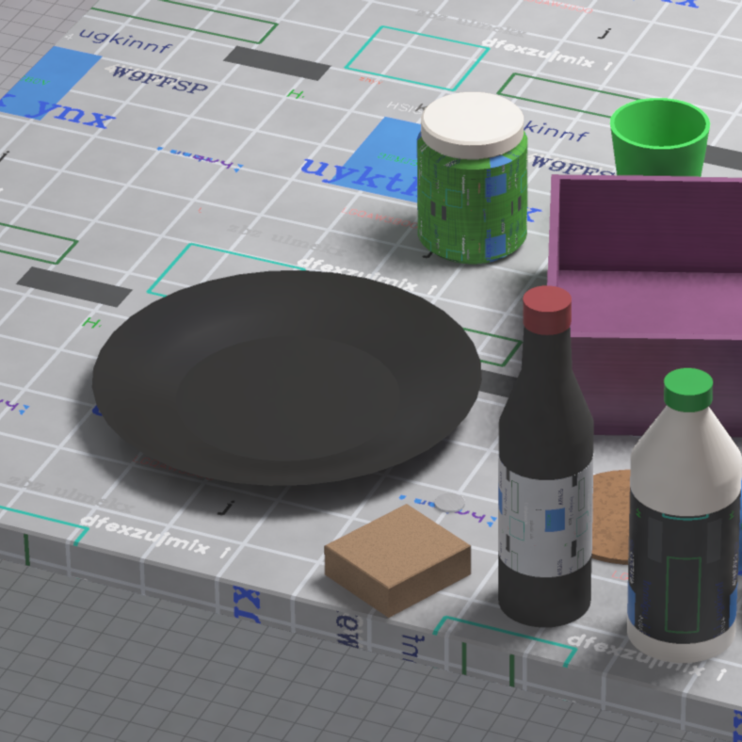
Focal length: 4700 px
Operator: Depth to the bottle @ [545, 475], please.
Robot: 2.94 metres
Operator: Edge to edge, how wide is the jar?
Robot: 0.08 metres
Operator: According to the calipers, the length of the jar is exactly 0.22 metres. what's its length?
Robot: 0.22 metres
